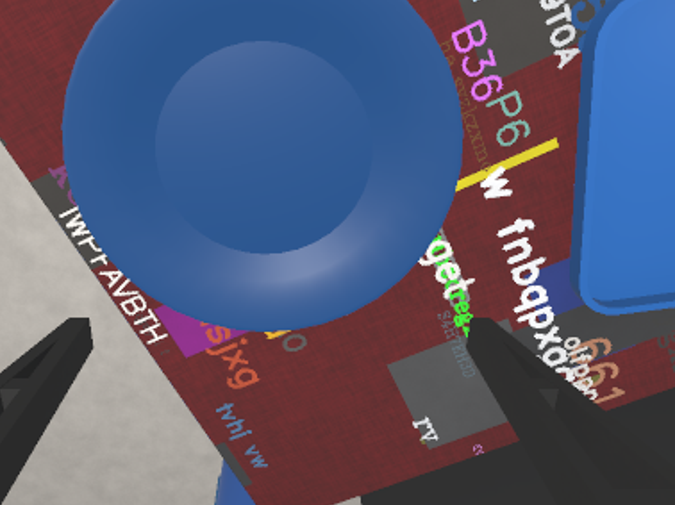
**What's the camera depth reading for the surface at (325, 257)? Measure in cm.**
It's roughly 36.3 cm from the lens.

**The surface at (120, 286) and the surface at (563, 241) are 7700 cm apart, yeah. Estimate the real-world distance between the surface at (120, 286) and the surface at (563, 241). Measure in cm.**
That 7700 cm doesn't fit this picture. I'd estimate 31.9 cm.

